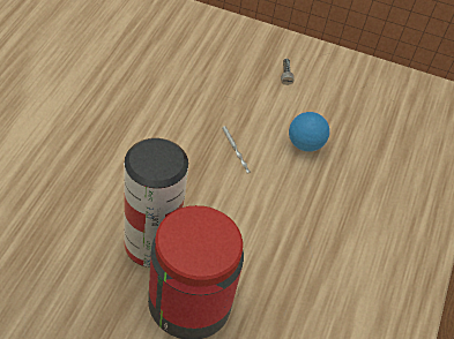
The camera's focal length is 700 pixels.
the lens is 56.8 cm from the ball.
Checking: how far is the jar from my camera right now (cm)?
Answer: 41.9 cm from the camera.
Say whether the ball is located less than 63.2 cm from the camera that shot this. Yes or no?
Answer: Yes.
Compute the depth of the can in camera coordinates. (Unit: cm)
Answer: Depth: 44.1 cm.
